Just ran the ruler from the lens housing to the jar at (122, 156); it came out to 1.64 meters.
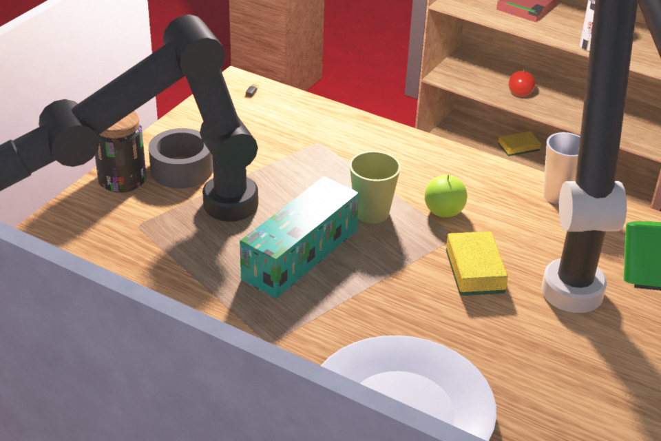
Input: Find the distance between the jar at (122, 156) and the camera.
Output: 1.64 meters
